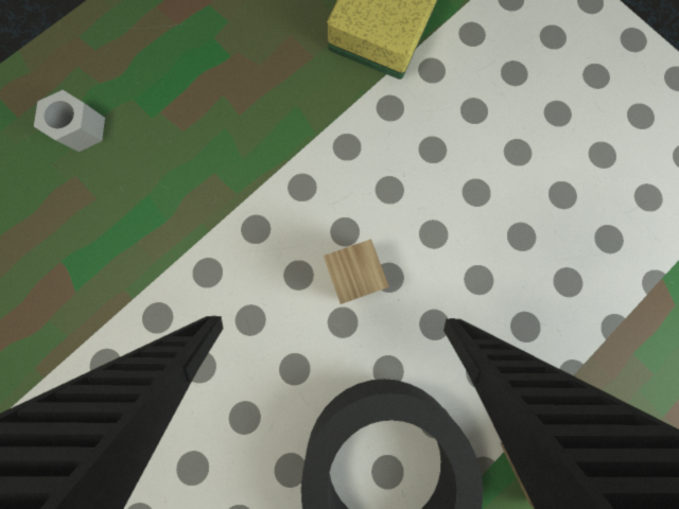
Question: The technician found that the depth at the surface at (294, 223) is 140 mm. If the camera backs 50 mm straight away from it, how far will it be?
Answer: Going by the figure you gave, it's 190 mm.

